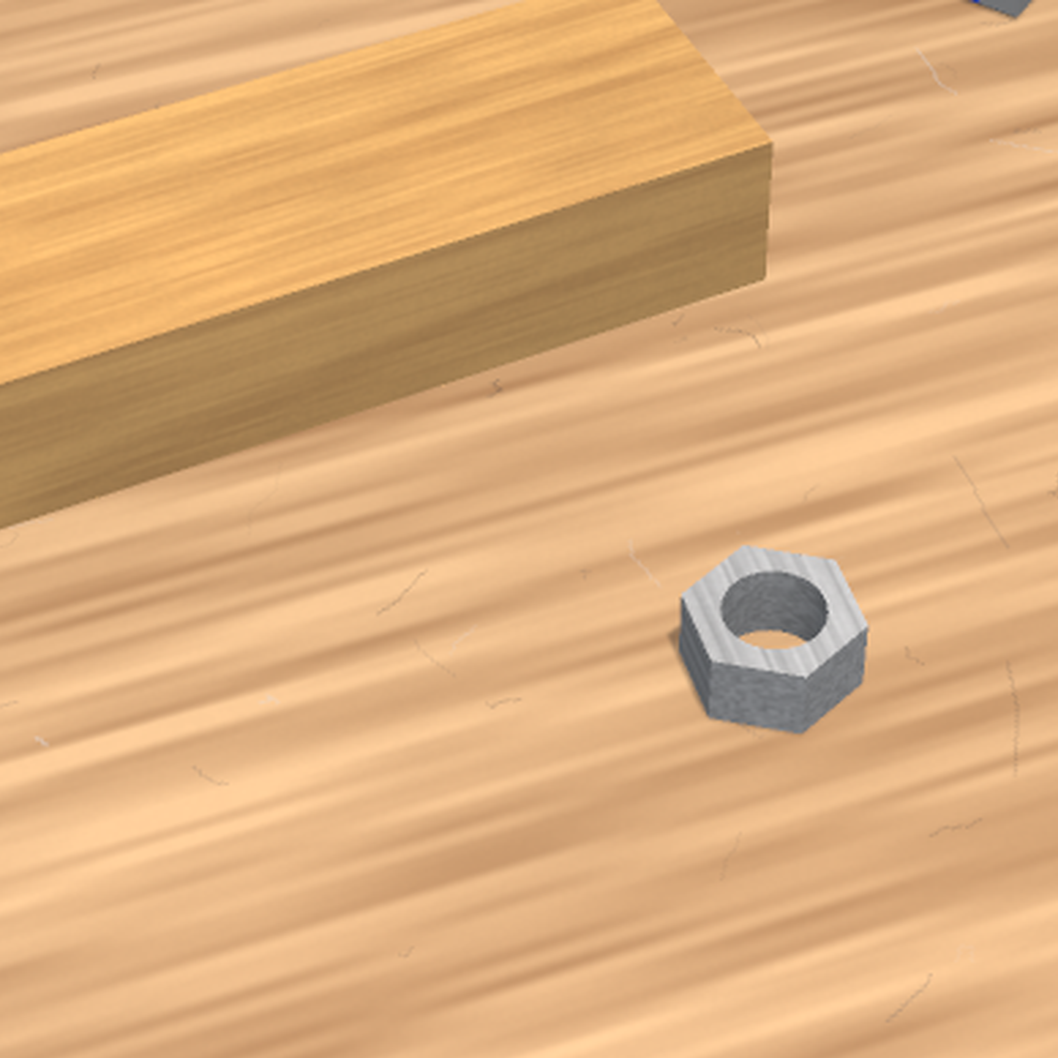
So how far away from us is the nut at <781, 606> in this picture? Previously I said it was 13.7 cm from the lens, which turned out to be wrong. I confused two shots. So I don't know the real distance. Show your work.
Actual span ≈ 1.8 cm
Edge pixels: (680, 624), (863, 654)
Span in pixels = √((863 − 680)² + (654 − 624)²) = 185 px
Focal length ≈ 3490 px
Distance = focal length × actual span / span in pixels = 3490 × 1.8 / 185 = 34.0 cm
